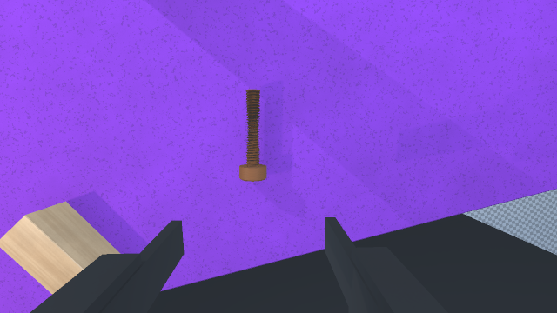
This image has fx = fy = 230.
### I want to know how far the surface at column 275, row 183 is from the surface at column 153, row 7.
238 millimetres

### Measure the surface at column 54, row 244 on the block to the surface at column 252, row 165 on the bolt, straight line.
215 millimetres

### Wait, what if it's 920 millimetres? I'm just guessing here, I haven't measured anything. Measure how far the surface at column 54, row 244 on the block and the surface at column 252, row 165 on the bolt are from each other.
215 millimetres

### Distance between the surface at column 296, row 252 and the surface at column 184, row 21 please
299 millimetres

